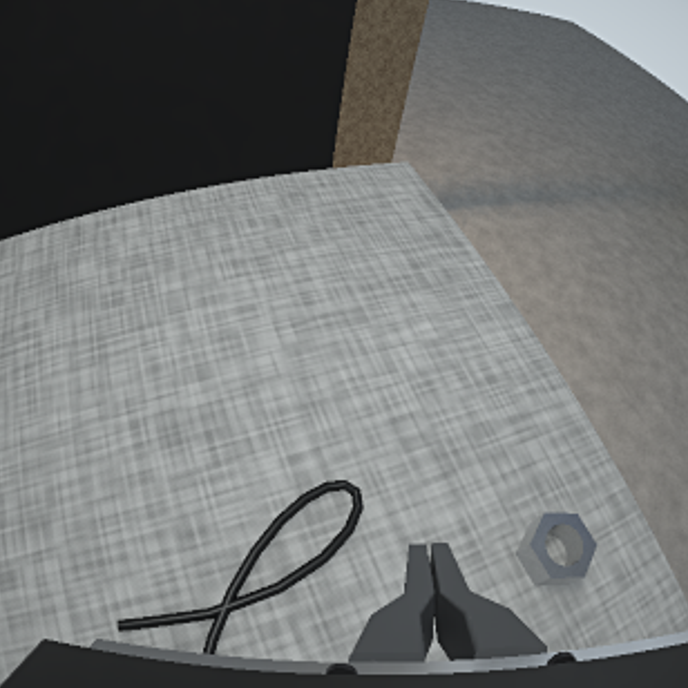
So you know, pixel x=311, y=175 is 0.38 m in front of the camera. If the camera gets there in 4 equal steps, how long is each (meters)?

0.095 metres

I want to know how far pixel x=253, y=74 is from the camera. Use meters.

0.475 metres

